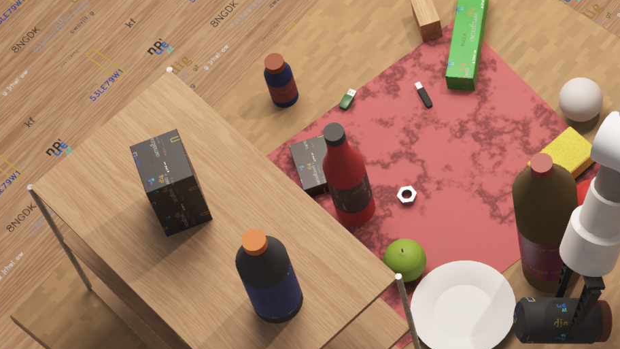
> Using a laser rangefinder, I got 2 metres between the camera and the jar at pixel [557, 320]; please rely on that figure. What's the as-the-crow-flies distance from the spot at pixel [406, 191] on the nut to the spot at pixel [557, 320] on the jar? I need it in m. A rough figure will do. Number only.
0.3
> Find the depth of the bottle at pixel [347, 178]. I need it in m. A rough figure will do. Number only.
2.2
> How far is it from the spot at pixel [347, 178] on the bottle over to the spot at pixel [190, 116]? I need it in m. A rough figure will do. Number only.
0.2
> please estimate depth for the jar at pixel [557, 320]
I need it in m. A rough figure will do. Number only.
2
